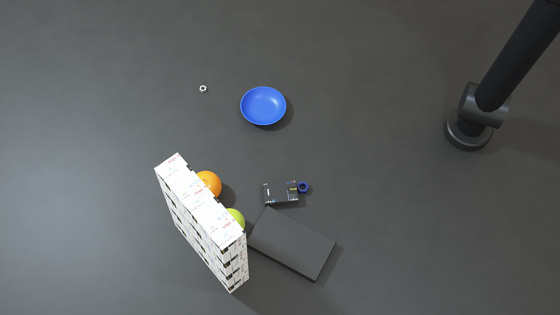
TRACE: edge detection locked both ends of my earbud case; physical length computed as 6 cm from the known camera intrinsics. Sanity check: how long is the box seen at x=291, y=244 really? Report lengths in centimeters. 18 cm or so.
